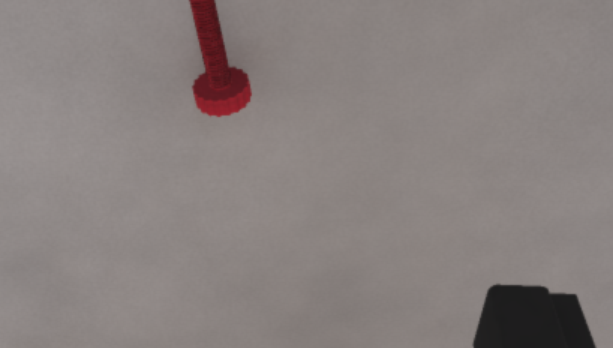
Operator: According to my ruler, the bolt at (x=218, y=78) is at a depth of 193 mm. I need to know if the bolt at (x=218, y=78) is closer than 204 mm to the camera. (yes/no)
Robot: Yes.
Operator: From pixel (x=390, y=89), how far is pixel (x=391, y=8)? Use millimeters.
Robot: About 25 mm.
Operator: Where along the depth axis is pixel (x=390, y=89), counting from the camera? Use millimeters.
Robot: About 213 mm.
